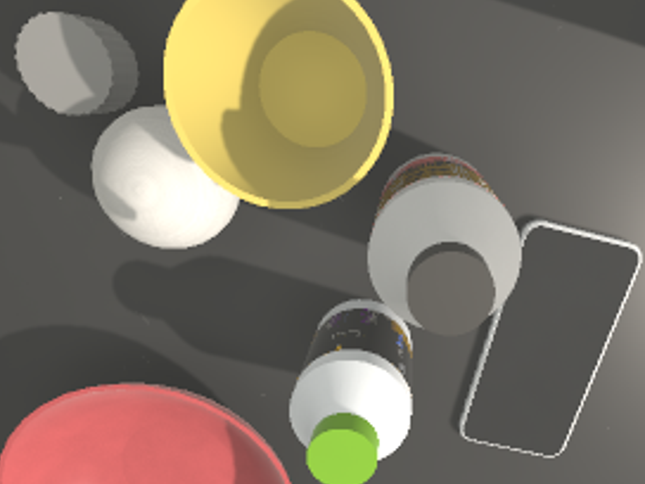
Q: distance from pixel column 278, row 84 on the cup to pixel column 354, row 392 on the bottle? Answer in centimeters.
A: 16.1 cm
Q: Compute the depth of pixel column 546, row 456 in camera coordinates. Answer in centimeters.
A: 34.5 cm
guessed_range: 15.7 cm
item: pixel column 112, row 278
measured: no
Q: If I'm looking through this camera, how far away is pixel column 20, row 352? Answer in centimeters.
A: 38.6 cm
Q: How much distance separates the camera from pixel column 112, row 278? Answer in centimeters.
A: 36.5 cm
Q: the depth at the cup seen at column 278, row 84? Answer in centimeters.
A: 32 cm
